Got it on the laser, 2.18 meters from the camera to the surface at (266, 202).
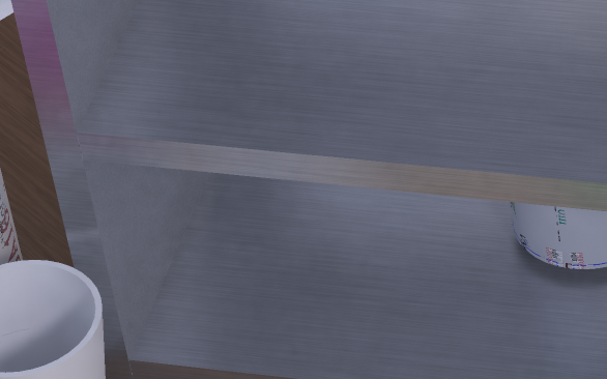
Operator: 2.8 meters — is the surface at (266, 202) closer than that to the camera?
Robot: Yes.
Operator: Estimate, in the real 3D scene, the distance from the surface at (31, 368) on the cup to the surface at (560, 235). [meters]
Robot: 0.25 meters.
